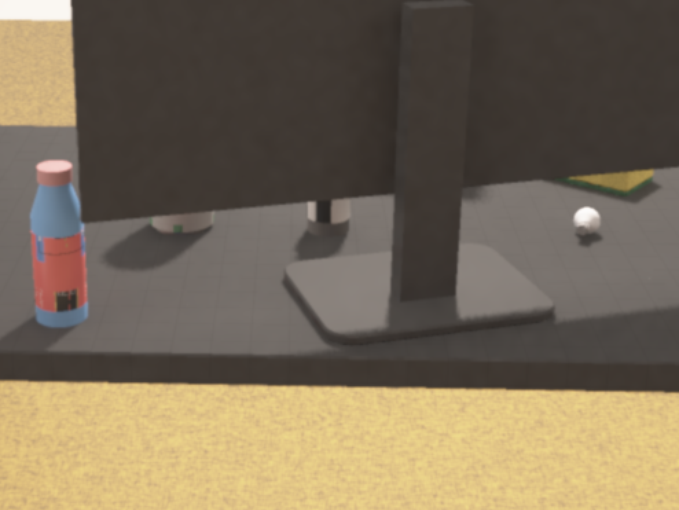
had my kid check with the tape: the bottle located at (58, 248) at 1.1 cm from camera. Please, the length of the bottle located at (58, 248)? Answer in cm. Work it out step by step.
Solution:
1.1 cm can't be right, so I'll go by the picture.
Depth ~ 114.6 cm
Edges: (53, 161), (62, 325)
Apparent size = sqrt((62 - 53)**2 + (325 - 161)**2) = 164 px
Focal length ~ 1310 px
True size = depth * apparent size / focal length = 114.6 * 164 / 1310 = 14.3 cm
